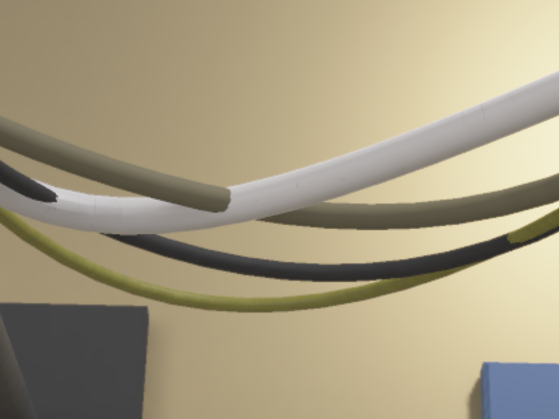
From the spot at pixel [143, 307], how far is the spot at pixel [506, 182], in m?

0.168m

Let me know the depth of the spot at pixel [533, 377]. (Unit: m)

0.635m

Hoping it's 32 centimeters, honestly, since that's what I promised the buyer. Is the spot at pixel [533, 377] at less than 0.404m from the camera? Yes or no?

No

